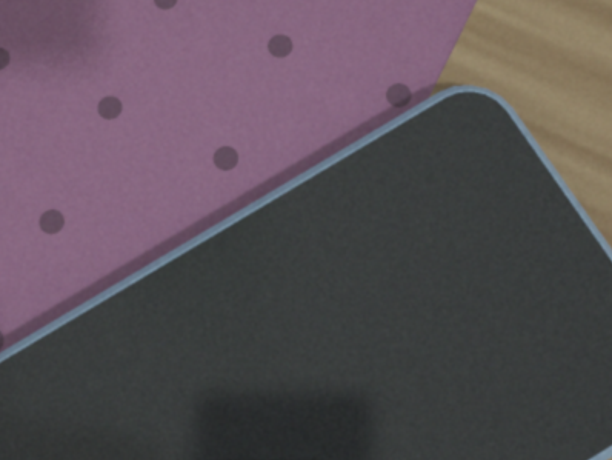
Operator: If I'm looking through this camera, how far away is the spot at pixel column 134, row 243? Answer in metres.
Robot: 0.177
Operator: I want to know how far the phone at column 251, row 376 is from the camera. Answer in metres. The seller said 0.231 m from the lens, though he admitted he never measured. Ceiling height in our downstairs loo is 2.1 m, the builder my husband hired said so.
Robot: 0.163
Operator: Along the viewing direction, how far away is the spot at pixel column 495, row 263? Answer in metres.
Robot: 0.169
